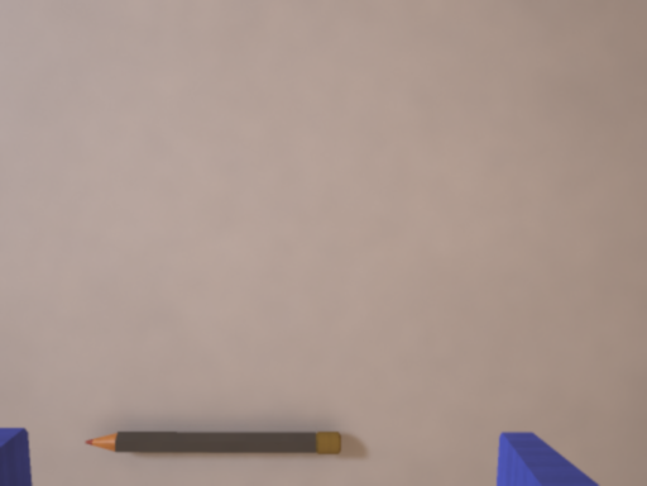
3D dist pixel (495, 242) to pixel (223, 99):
12.4 cm.
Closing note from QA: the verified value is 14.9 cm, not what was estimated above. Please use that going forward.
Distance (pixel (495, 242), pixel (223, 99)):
14.9 cm.
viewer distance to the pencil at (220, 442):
26.7 cm.
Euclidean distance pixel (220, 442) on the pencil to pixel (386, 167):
15.4 cm.
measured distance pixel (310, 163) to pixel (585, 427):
19.5 cm.
